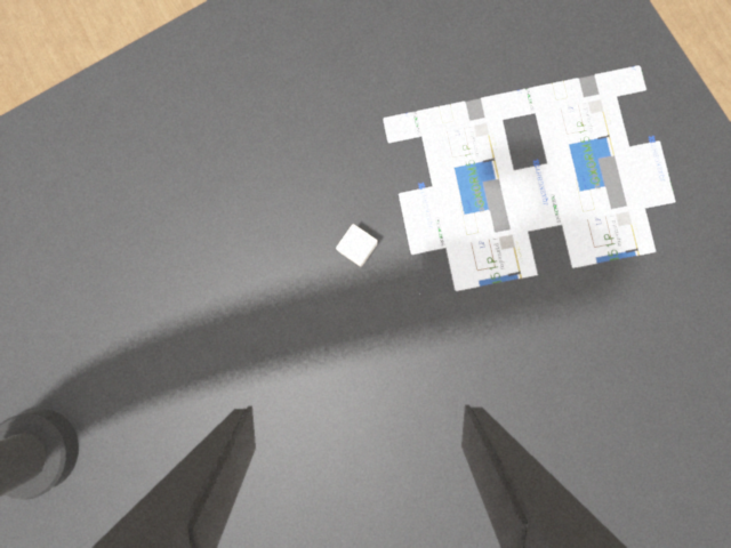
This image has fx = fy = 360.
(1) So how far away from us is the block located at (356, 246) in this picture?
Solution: 37.4 centimetres.
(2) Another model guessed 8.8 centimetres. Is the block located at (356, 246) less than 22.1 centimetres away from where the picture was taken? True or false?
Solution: False.
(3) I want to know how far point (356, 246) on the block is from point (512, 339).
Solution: 19.9 centimetres.
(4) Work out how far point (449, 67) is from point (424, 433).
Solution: 41.4 centimetres.
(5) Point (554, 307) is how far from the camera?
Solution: 39.5 centimetres.
